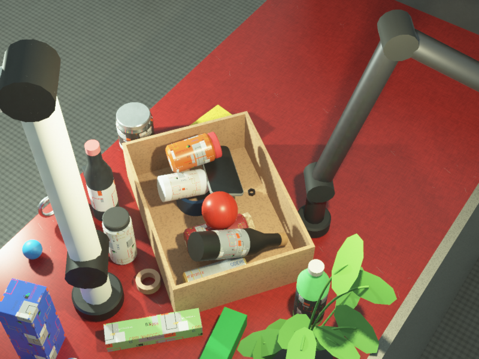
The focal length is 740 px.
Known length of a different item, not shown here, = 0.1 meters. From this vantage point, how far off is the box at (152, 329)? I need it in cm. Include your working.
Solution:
Actual span: about 5.4 cm
Opposite edges: (150, 316), (155, 343)
Apparent span = sqrt((155 - 150)^2 + (343 - 316)^2) = 27 px
Distance = focal length * actual span / apparent span = 740 * 5.4 / 27 = 148.0 cm
